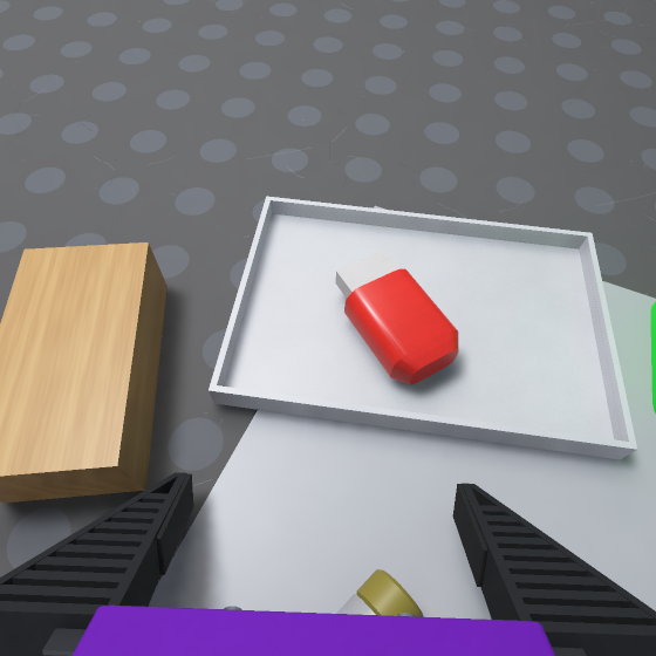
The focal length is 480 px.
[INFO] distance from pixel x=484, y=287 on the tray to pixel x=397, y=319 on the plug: 5.4 cm
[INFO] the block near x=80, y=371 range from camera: 15.6 cm
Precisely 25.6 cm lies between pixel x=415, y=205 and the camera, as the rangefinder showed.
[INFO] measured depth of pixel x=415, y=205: 25.6 cm
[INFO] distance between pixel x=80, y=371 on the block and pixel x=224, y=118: 19.1 cm
